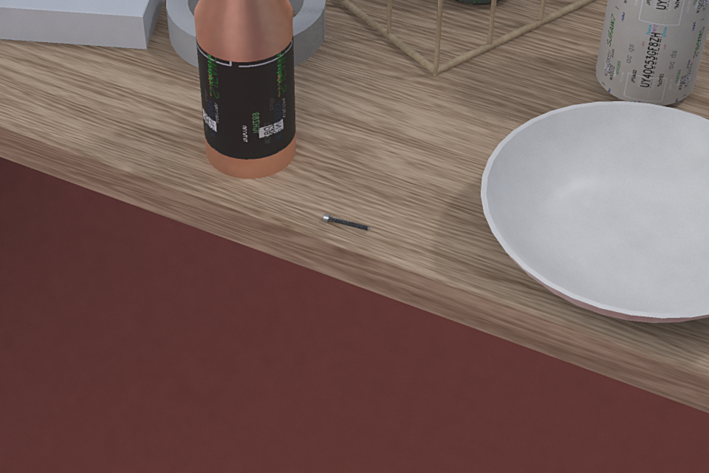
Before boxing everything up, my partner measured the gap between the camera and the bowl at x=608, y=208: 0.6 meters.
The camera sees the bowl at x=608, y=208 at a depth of 0.6 meters.
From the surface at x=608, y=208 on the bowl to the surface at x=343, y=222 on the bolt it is 0.123 meters.
